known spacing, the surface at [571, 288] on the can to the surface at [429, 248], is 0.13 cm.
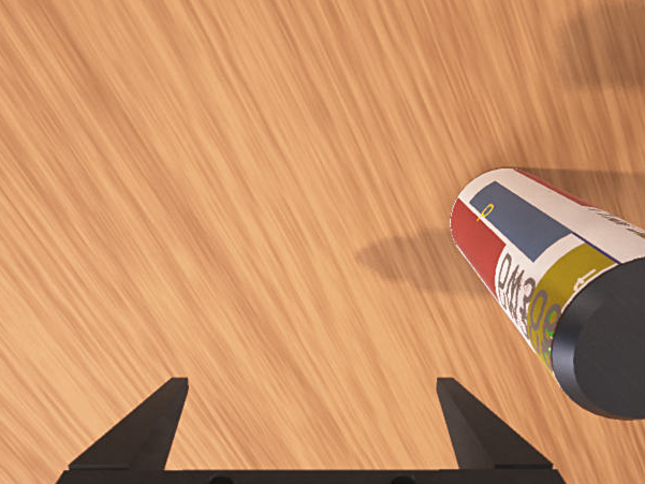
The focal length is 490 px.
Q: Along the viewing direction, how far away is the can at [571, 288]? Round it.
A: 0.14 metres
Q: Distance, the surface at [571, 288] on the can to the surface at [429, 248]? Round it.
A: Roughly 0.13 metres. The 0.13 cm figure must have the wrong number or unit.
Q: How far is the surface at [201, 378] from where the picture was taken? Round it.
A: 0.3 metres
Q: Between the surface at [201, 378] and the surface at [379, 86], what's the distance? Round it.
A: 0.2 metres
